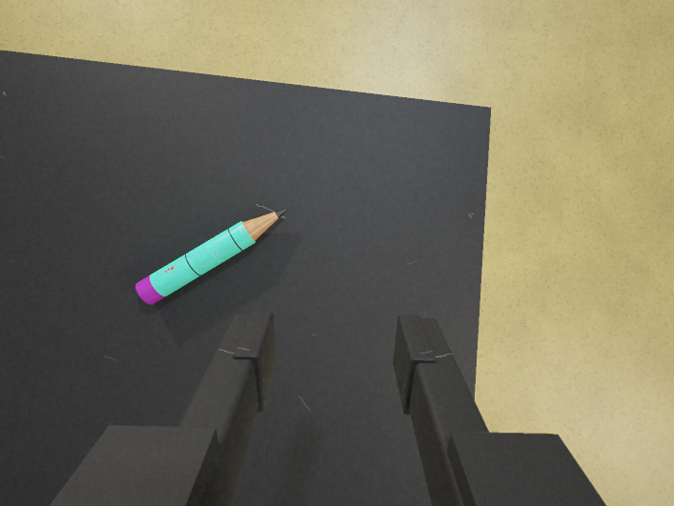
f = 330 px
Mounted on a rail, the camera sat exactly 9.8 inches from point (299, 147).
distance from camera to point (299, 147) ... 9.8 inches
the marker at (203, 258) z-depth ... 8.8 inches
